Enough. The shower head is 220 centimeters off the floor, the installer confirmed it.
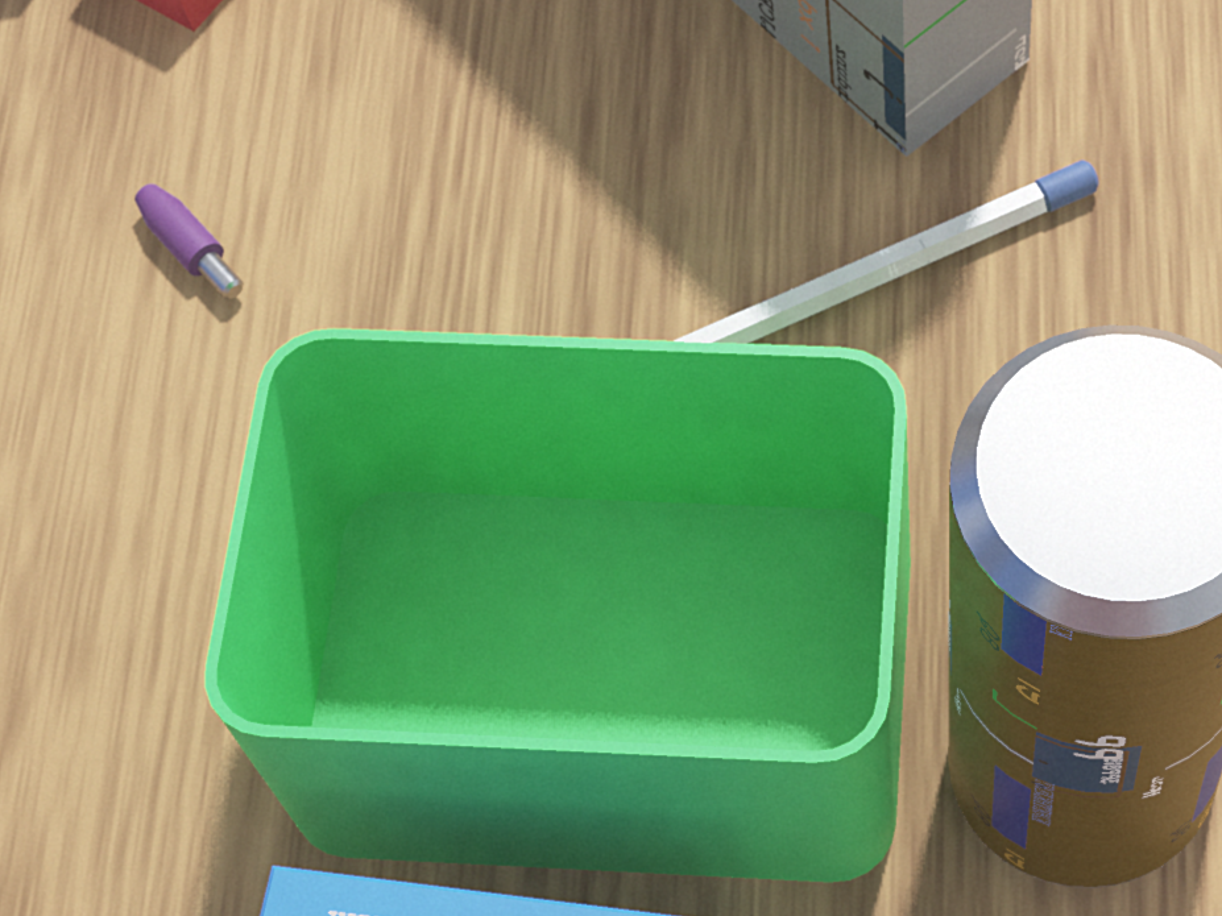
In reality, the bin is 12.3 centimeters wide.
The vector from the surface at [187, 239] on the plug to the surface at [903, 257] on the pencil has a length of 15.6 centimeters.
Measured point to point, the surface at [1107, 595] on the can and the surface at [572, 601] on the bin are 17.4 centimeters apart.
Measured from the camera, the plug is 55.8 centimeters away.
